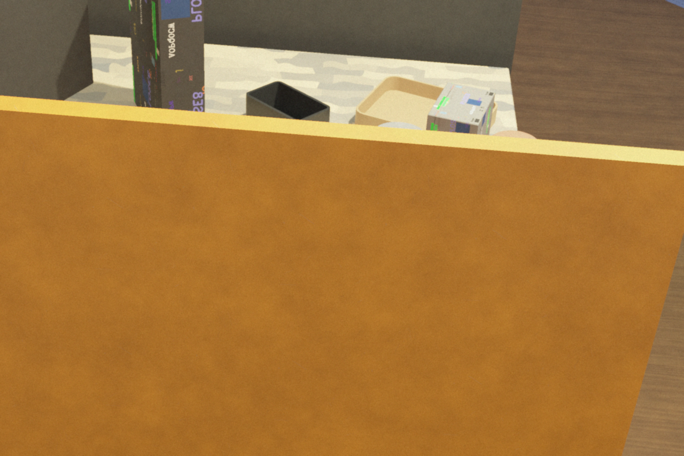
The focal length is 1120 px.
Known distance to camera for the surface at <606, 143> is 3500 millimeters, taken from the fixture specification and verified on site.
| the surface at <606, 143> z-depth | 3500 millimeters. |
